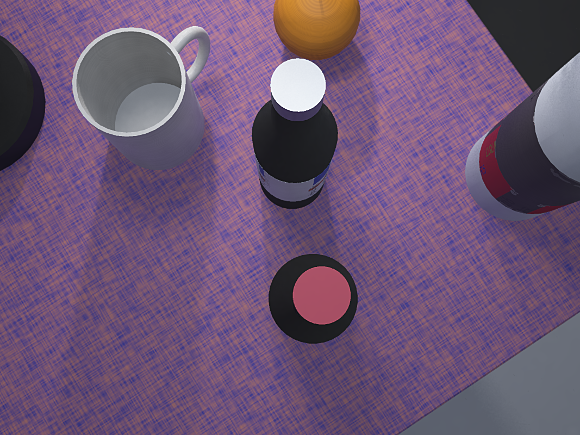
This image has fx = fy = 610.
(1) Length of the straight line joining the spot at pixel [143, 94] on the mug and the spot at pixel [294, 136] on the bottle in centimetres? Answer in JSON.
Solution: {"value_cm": 24.6}
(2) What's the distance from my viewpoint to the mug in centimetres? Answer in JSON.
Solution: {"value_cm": 56.4}
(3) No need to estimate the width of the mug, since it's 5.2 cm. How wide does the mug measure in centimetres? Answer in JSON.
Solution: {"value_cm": 5.2}
